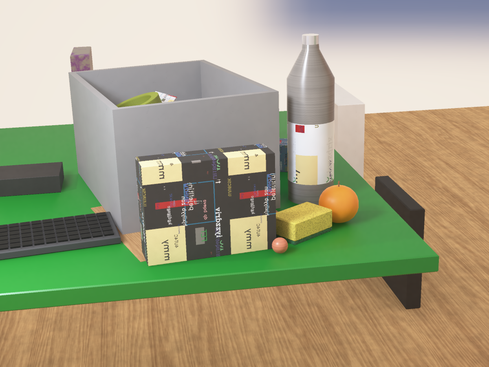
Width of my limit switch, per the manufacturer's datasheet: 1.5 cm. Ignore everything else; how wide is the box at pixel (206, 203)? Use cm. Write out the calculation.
Depth ~ 122.9 cm
Edges: (139, 211), (275, 197)
Apparent size = sqrt((275 - 139)**2 + (211 - 197)**2) = 137 px
Focal length ~ 780 px
Real size = depth * apparent size / focal length = 122.9 * 137 / 780 = 21.6 cm
